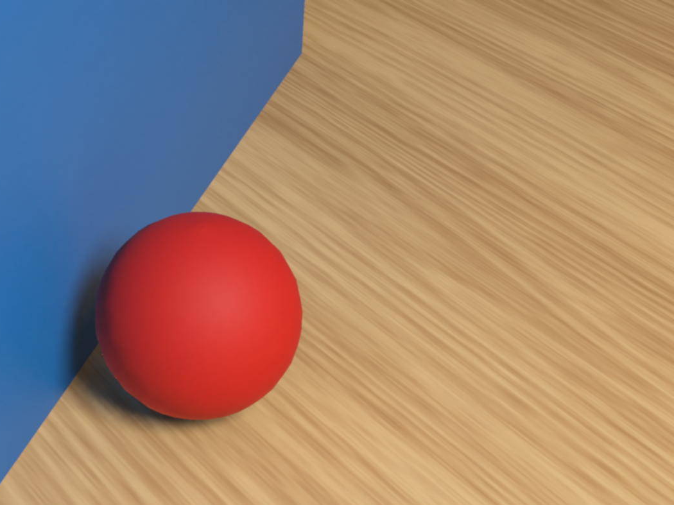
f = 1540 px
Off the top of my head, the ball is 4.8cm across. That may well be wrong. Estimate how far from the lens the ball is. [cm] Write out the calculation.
Real size ≈ 4.8 cm
Edges: (95, 315), (302, 315)
Size in the image = 302 − 95 = 207 px
Depth = focal length × real size / size in the image = 1540 × 4.8 / 207 = 35.7 cm
